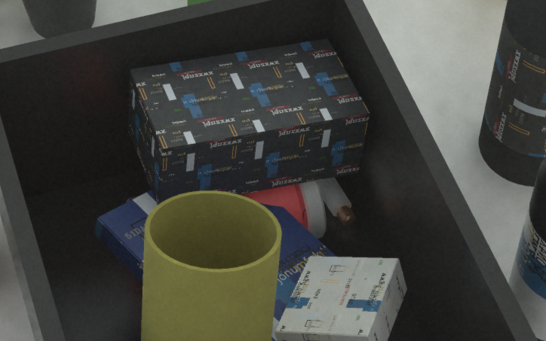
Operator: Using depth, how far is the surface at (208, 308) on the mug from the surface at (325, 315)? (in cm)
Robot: 12.9 cm
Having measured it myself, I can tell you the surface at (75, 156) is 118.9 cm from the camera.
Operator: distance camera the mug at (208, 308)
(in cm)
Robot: 90.4 cm
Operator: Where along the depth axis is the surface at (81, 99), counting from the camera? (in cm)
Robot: 113.8 cm
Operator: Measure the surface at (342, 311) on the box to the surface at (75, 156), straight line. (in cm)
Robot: 29.6 cm
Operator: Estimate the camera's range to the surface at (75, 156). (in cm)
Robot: 118.9 cm
